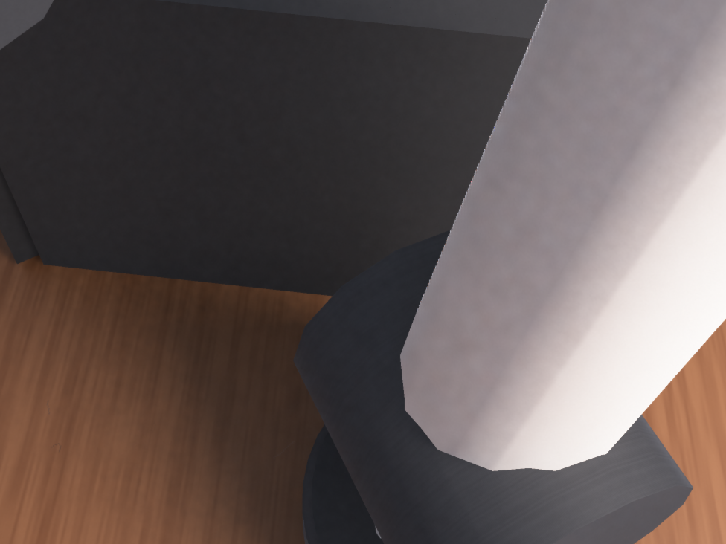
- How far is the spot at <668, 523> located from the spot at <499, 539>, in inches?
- 7.2 inches
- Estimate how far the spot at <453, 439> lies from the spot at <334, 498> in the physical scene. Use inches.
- 4.8 inches
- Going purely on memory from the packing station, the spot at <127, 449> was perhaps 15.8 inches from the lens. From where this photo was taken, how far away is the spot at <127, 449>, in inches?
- 16.7 inches
